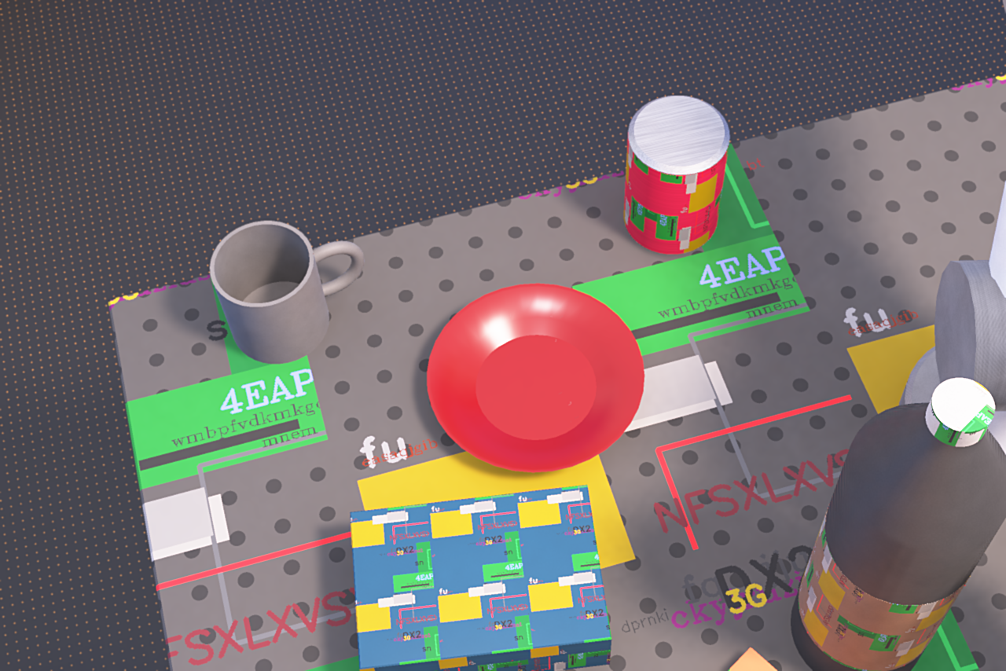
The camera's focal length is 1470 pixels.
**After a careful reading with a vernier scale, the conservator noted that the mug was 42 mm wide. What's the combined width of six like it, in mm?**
252 mm.

